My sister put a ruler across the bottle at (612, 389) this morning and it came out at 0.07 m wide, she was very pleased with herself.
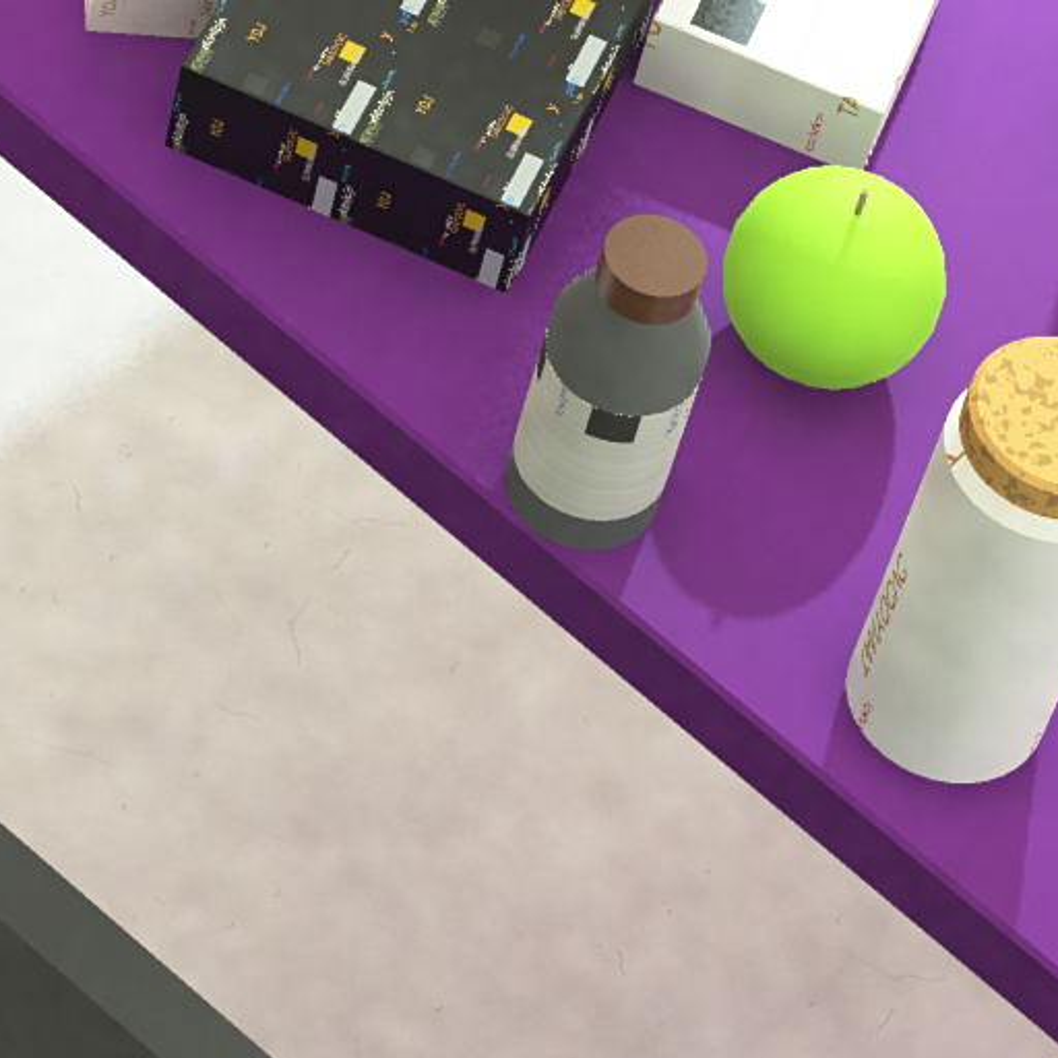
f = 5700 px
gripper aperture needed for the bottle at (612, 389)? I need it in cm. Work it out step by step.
Physical span ≈ 7.0 cm, as given
Answer: 7.0 cm
